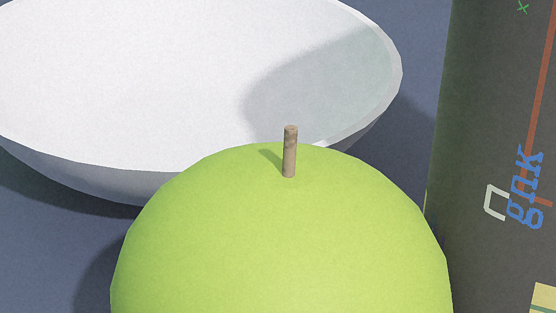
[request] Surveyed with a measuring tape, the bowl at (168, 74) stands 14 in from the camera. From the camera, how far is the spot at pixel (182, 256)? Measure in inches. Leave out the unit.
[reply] 7
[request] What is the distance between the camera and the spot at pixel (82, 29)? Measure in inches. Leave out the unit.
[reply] 14
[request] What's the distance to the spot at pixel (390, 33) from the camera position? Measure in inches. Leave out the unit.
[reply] 16
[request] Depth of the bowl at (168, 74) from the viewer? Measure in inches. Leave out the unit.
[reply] 14
